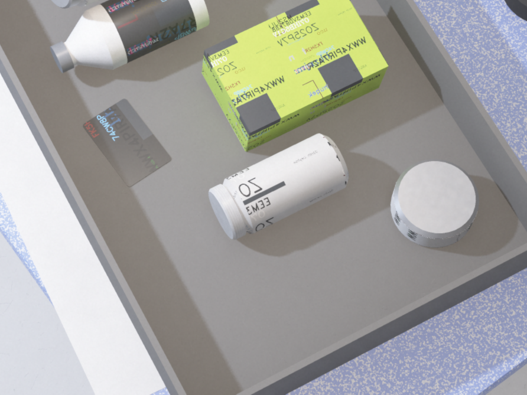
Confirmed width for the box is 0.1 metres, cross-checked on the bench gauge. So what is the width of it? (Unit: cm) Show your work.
Real size ≈ 10.0 cm, as given
So the width is 10.0 cm.
